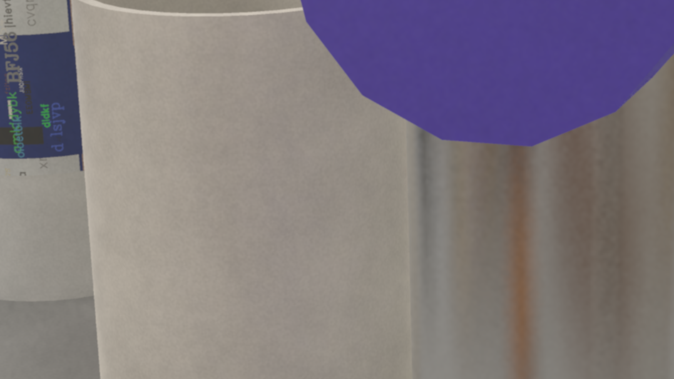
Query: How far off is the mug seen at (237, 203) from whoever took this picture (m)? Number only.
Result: 0.439
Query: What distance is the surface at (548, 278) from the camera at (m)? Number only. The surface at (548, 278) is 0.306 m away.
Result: 0.306
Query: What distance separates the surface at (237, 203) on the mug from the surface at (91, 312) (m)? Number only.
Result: 0.149
